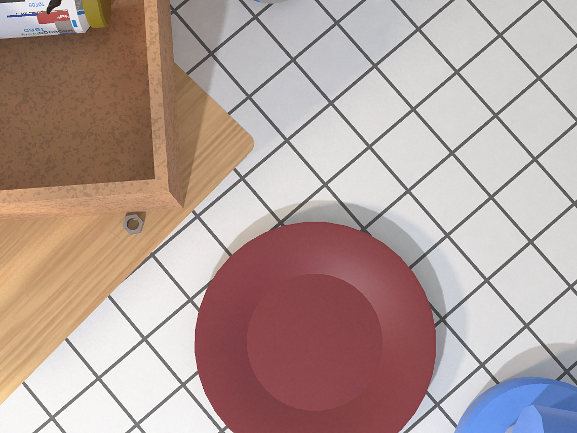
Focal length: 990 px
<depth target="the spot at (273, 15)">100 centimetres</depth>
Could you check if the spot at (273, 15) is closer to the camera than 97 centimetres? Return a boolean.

false

